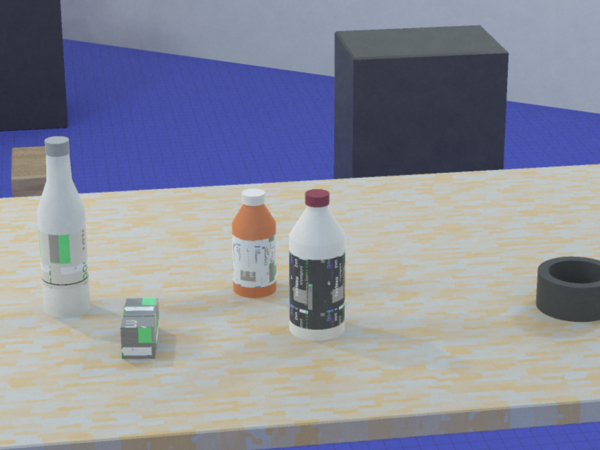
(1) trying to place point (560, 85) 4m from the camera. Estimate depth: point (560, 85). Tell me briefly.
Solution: The z-distance from the camera to point (560, 85) is 5.03m.
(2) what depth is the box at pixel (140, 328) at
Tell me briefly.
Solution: The camera depth at the box at pixel (140, 328) is 1.95m.
